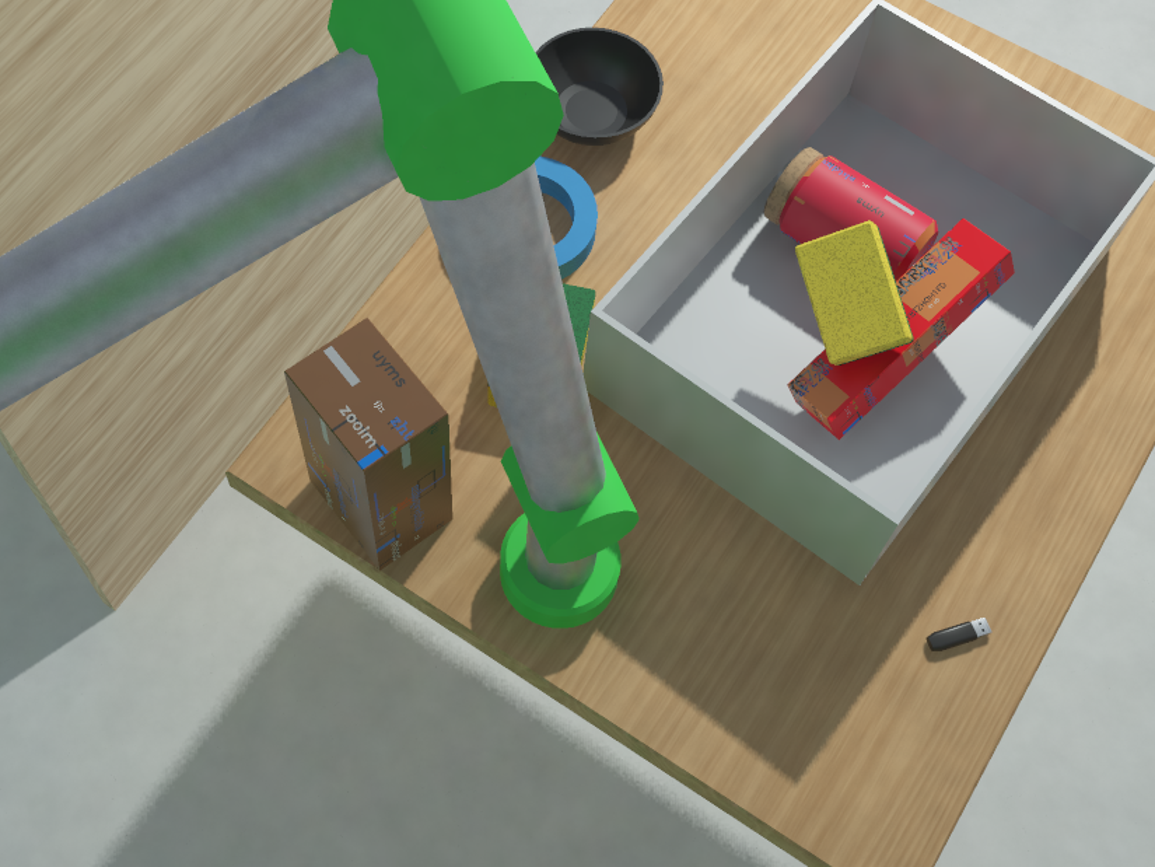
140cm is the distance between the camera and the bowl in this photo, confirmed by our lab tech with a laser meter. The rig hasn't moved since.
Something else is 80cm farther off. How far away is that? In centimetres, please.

Going by the figure you gave, it's 220cm.

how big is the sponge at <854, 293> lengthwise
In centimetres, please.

The longest visible dimension of the sponge at <854, 293> is 9.7cm.

